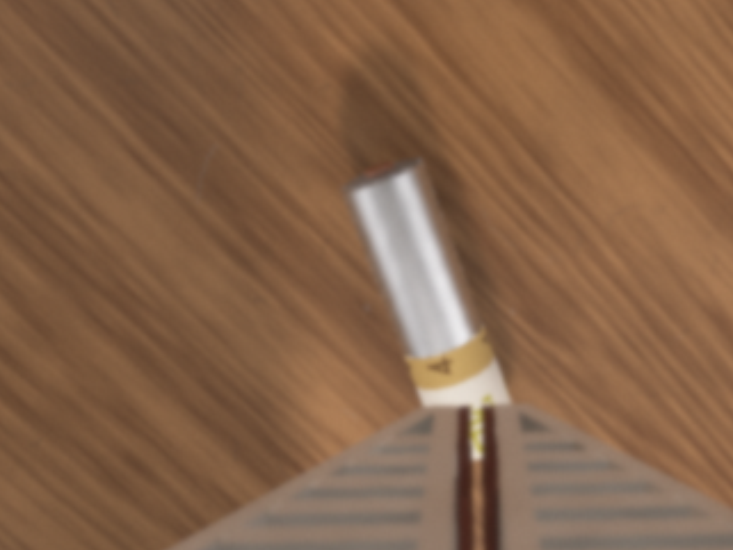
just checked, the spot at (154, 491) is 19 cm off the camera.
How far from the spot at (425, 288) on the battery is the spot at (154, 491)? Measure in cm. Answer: 6.7 cm
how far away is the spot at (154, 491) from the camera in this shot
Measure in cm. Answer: 19 cm
